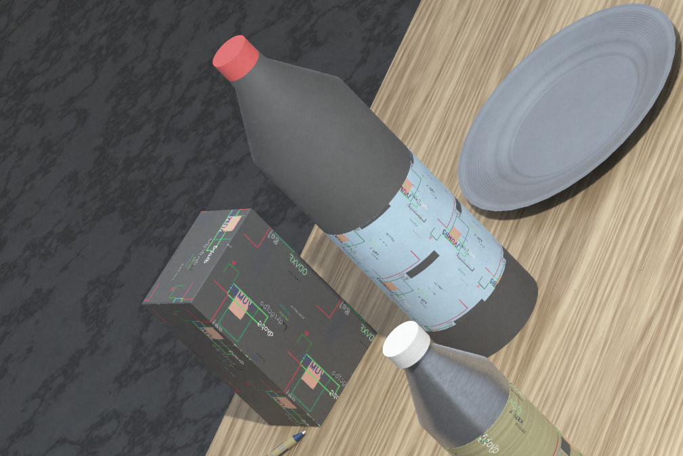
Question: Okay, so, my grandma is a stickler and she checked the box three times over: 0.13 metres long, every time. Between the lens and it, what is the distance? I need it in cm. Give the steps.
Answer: Physical size ~ 13.0 cm (from the question)
Edge pixels: (181, 242), (340, 392)
Size in pixels = sqrt((340 - 181)**2 + (392 - 242)**2) = 219 px
Focal length ~ 3420 px
Depth = focal length * physical size / size in pixels = 3420 * 13.0 / 219 = 203.0 cm
